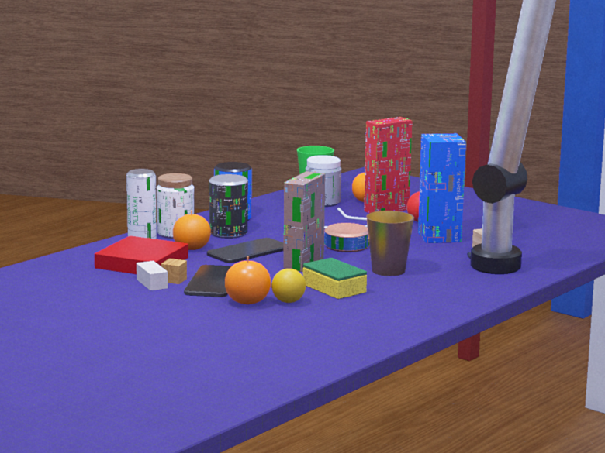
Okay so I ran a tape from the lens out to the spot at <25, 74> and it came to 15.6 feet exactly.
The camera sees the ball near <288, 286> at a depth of 5.9 feet.
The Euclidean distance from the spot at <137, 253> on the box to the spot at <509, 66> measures 1.8 feet.
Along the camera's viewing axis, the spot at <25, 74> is 15.6 feet out.
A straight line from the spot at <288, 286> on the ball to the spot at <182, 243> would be 0.8 feet long.
